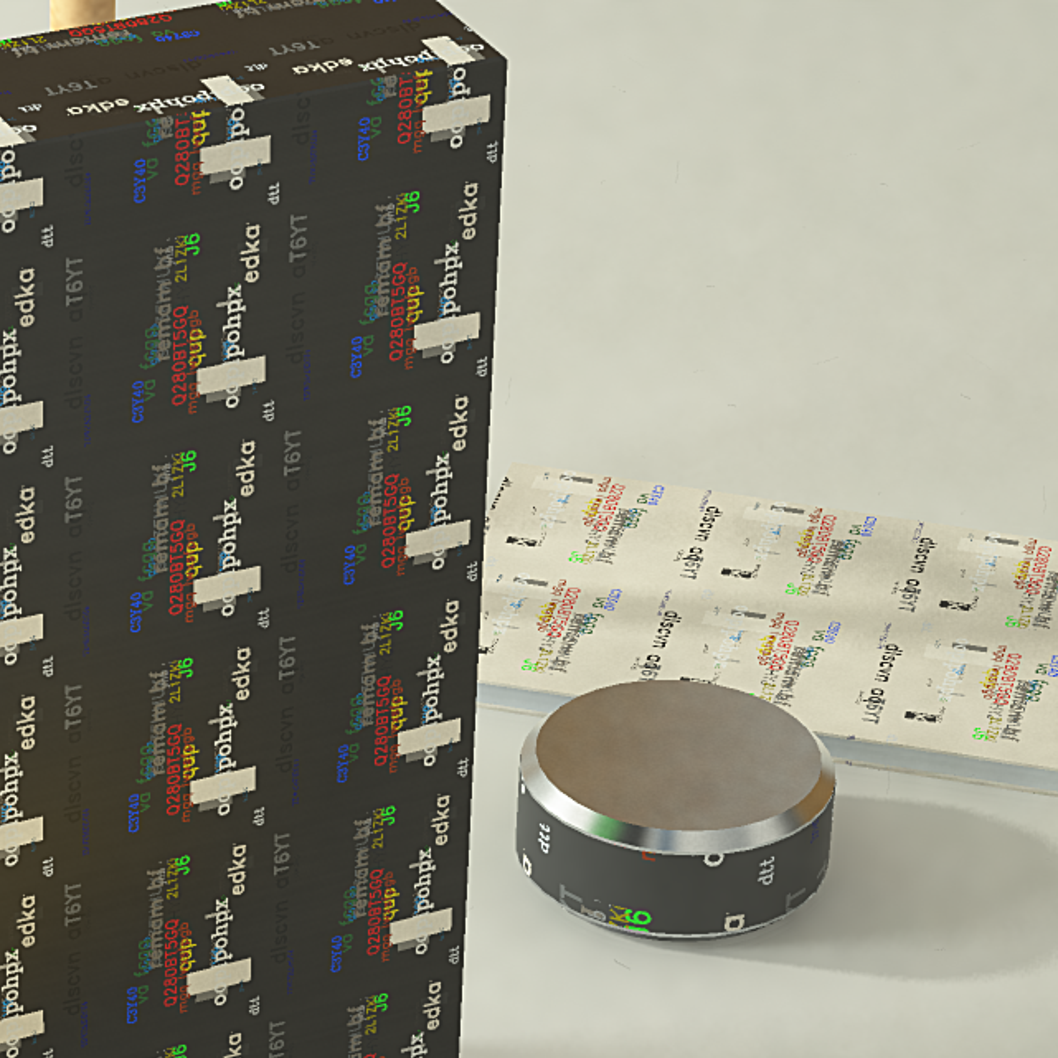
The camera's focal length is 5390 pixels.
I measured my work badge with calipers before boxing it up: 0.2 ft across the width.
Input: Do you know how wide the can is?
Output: 0.3 ft.
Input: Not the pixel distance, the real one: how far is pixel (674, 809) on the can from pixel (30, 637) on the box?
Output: 0.9 ft.
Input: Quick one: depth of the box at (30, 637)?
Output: 4 ft.
